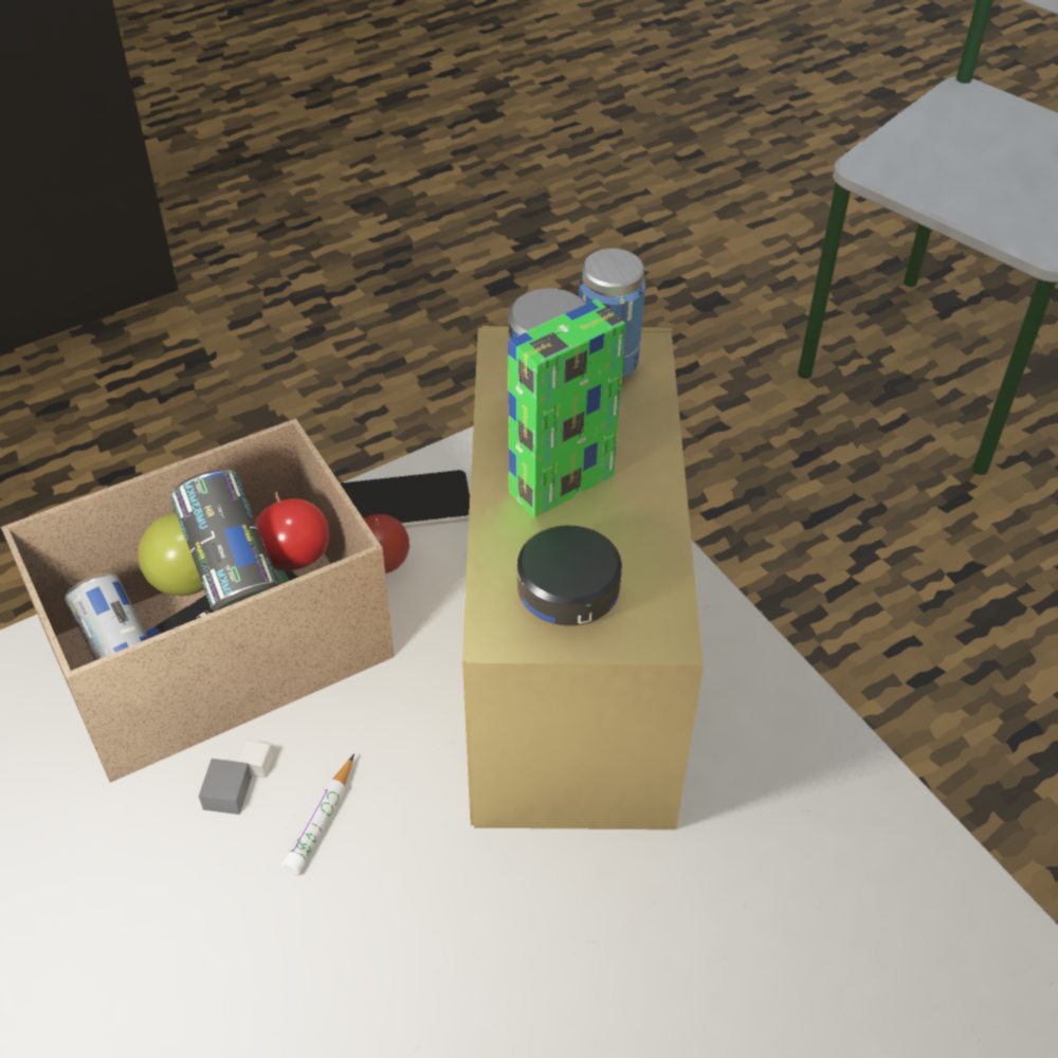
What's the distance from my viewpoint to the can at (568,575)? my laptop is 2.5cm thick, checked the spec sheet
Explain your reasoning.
Real size ≈ 8.2 cm
Edge pixels: (517, 575), (620, 575)
Apparent size = 620 − 517 = 103 px
Focal length ≈ 1390 px
Distance from the camera = focal length × real size / apparent size = 1390 × 8.2 / 103 = 110.7 cm
